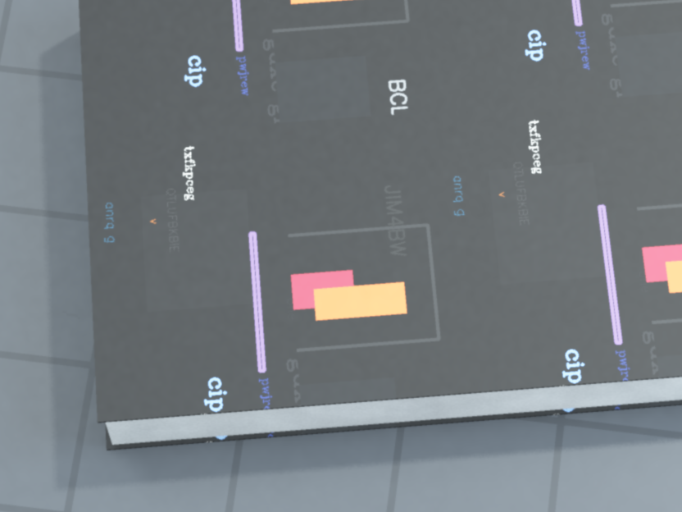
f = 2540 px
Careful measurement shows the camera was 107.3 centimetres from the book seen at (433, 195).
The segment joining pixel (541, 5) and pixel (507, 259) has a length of 12 centimetres.
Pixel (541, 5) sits 110.6 centimetres from the camera.
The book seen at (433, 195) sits 107.3 centimetres from the camera.
